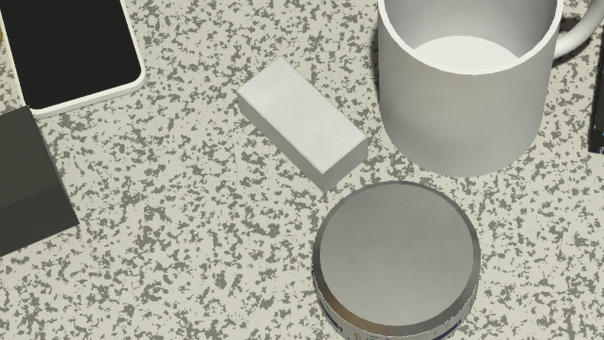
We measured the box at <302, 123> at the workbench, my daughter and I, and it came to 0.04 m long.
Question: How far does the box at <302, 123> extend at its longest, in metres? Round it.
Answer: 0.04 m

